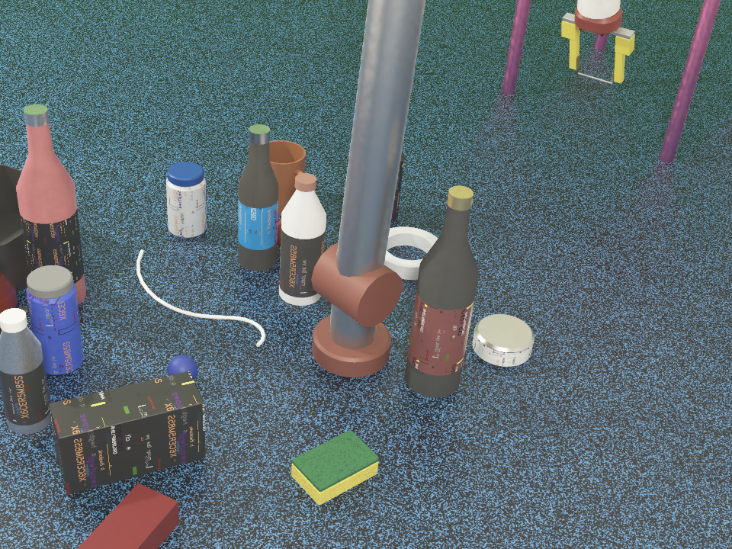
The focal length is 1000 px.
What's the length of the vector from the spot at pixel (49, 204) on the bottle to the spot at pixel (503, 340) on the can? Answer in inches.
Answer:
25.5 in
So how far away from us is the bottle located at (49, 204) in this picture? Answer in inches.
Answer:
52.4 in
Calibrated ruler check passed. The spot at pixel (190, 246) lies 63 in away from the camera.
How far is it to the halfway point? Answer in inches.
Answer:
31.5 in
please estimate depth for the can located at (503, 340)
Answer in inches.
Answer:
55.6 in
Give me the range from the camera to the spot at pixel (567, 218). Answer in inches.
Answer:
69.2 in
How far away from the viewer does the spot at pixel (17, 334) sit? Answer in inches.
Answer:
46.1 in
